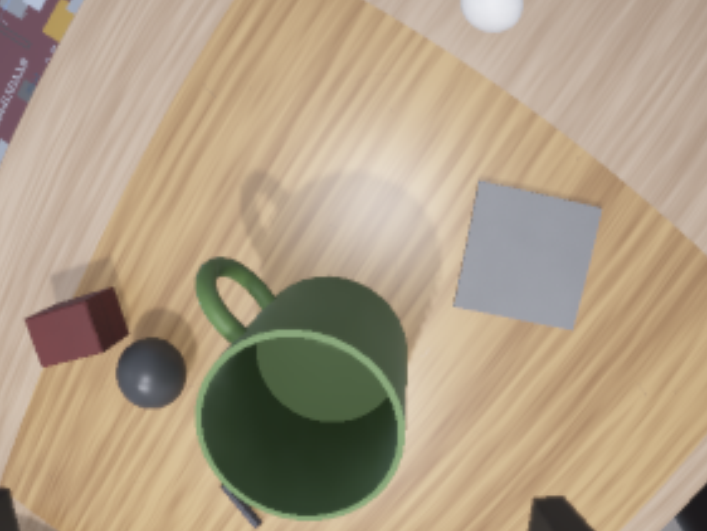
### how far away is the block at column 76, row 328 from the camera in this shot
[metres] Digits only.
0.315

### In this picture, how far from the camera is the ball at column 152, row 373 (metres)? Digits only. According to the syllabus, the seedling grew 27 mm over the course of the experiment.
0.313

